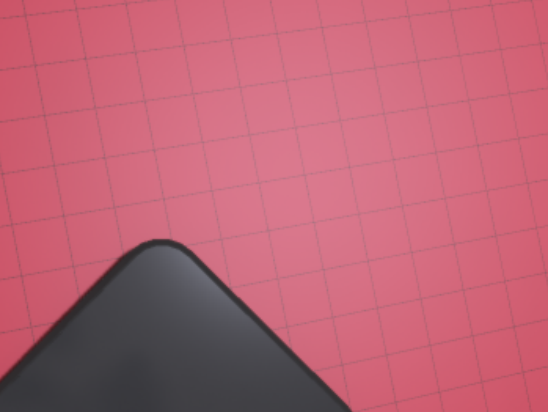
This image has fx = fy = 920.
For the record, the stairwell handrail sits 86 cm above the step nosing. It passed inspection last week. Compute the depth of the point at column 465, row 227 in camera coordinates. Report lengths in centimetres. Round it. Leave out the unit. 25
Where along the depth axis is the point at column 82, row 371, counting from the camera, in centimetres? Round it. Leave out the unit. 21
